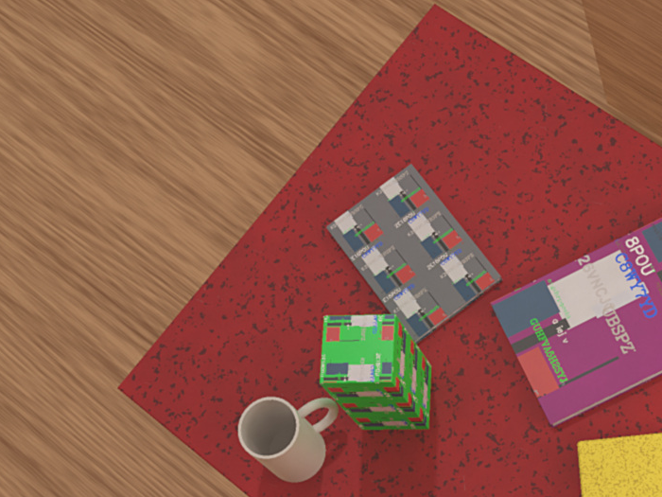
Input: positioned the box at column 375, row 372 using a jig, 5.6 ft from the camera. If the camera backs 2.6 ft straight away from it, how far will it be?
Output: 8.2 ft.
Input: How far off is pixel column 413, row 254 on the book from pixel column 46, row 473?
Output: 3.4 ft.
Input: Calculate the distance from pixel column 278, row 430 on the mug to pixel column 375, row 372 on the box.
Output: 0.8 ft.
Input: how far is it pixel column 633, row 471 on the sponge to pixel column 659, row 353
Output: 0.4 ft.
